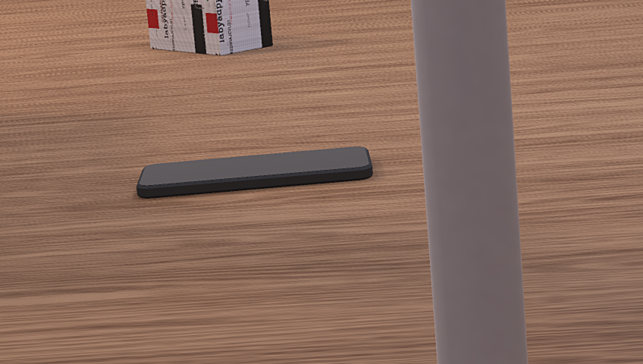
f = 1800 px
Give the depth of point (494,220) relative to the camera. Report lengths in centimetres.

53.4 centimeters, roughly.

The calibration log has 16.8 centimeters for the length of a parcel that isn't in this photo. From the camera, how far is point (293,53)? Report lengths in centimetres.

Depth: 165.9 centimeters.

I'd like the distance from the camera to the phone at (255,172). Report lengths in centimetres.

I'd say 110.2 centimeters.

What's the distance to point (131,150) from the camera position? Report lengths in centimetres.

Point (131,150) sits about 125.3 centimeters away.

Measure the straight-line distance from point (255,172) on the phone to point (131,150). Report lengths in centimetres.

About 17.7 centimeters, straight-line.

